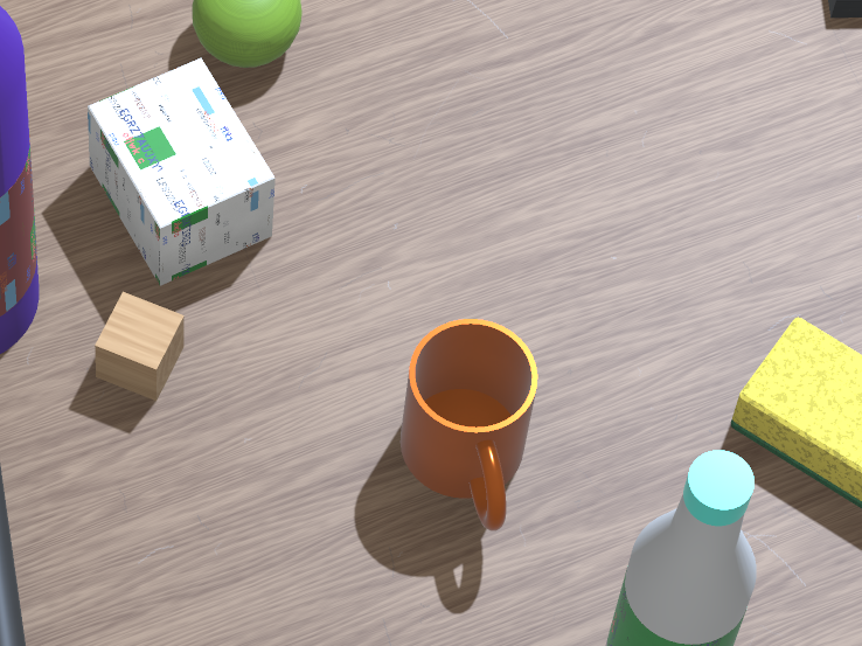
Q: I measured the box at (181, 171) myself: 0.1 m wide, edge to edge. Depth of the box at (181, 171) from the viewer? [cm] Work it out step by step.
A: Real size = 10.0 cm (given)
Endpoints: (115, 208), (246, 132)
Size in the image = sqrt((246 - 115)^2 + (208 - 132)^2) = 151 px
Focal length ≈ 3380 px
Depth = focal length * real size / size in the image = 3380 * 10.0 / 151 = 223.8 cm
